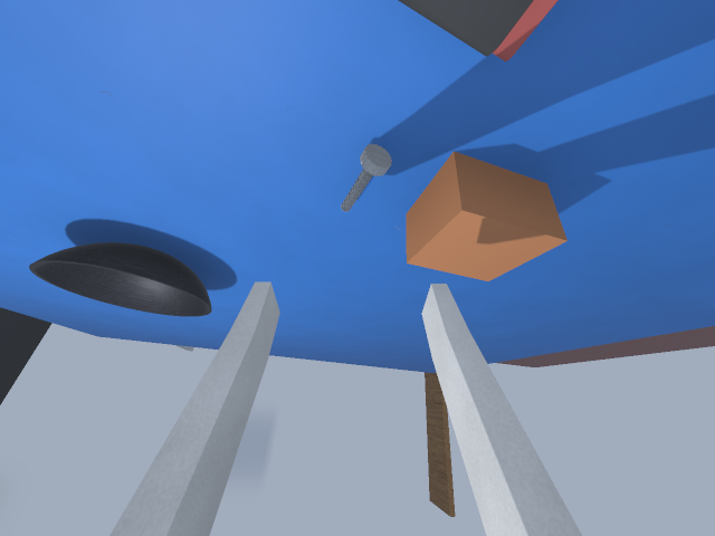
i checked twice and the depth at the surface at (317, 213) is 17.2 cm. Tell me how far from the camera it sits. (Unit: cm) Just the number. 17.2
